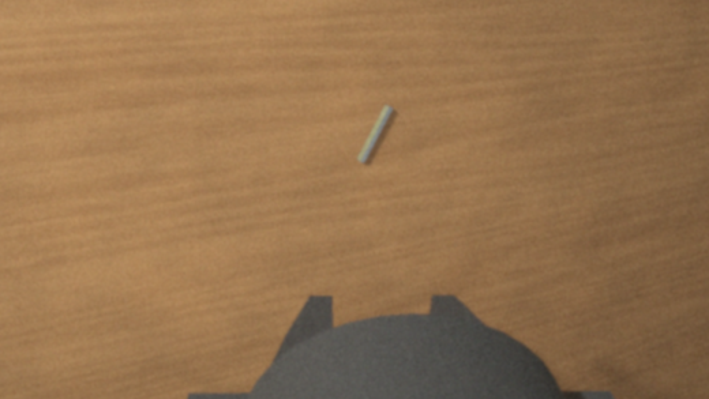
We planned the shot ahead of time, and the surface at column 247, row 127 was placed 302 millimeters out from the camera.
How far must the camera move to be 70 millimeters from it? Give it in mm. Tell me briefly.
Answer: That comes to 232 millimeters.
